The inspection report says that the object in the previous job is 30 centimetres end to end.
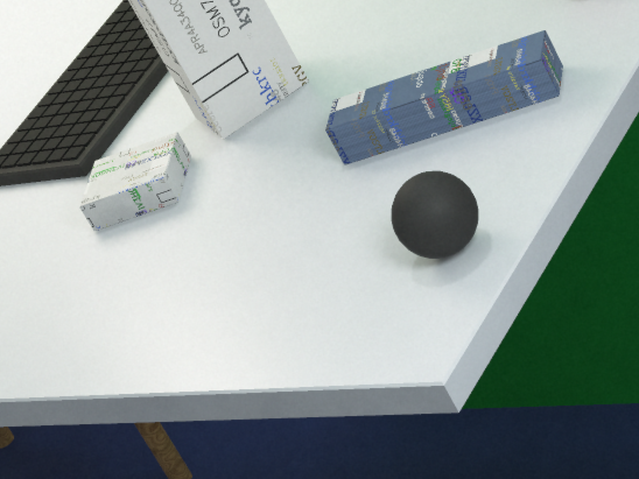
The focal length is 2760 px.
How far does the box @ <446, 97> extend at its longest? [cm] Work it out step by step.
Distance: about 226.0 cm
Endpoints: (329, 135), (560, 60)
Size in pixels = sqrt((560 - 329)^2 + (135 - 60)^2) = 243 px
True size = distance * size in pixels / focal length = 226.0 * 243 / 2760 = 19.9 cm
